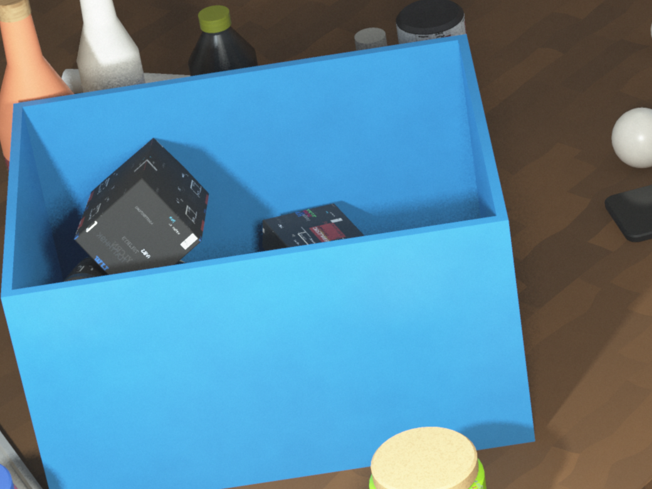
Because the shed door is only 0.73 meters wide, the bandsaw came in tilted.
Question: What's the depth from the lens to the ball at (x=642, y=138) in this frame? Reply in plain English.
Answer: About 2.48 meters.

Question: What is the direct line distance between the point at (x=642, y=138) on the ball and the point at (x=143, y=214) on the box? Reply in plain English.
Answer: roughly 0.53 meters

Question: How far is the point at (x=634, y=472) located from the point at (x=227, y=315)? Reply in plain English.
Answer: The distance is about 0.35 meters.

